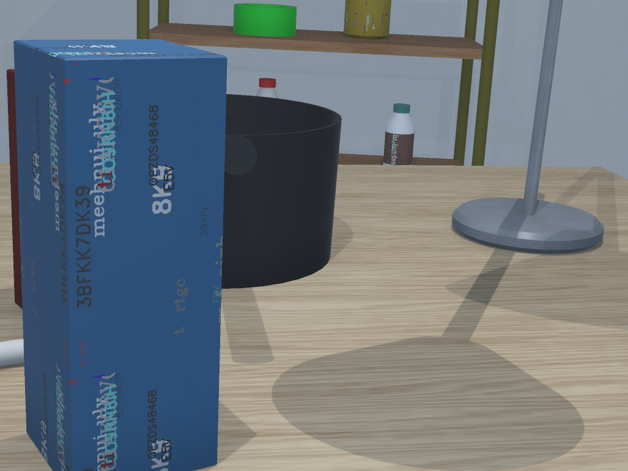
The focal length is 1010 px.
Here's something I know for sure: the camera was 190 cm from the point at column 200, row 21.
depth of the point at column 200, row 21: 190 cm.
